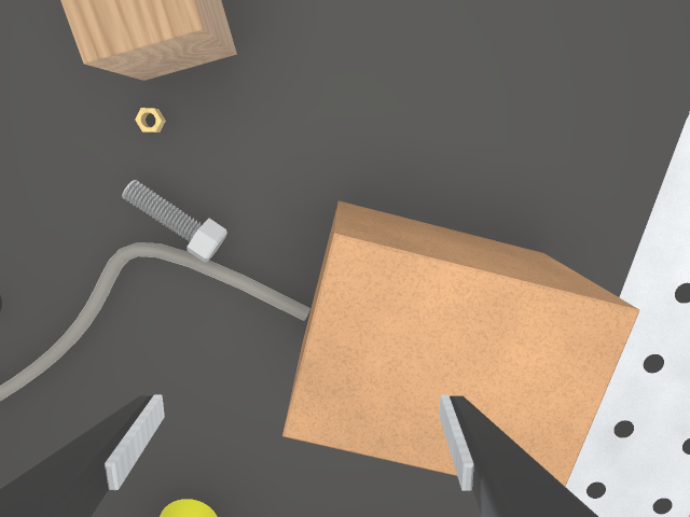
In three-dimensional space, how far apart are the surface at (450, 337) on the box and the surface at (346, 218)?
5.6 centimetres
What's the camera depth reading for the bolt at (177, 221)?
20.9 centimetres
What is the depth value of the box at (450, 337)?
15.1 centimetres
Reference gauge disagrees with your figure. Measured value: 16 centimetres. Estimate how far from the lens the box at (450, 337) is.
16 centimetres
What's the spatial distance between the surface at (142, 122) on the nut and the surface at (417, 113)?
12.3 centimetres
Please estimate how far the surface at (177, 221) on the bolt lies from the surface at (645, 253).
22.1 centimetres
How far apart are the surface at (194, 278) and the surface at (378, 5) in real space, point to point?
15 centimetres
